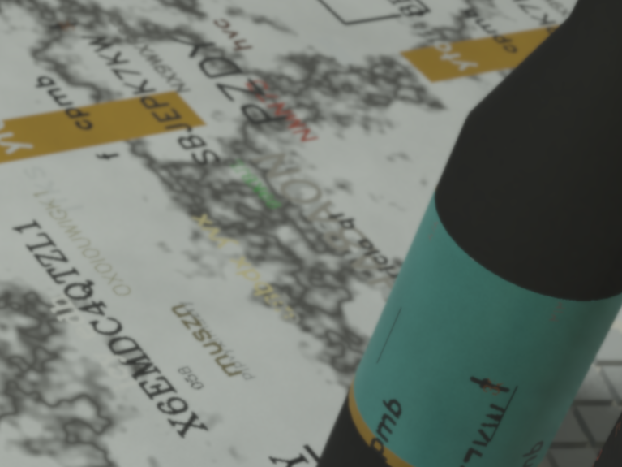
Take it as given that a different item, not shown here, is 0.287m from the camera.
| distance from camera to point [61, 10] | 0.786m |
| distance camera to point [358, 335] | 0.684m |
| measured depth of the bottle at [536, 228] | 0.52m |
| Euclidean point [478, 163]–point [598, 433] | 0.16m |
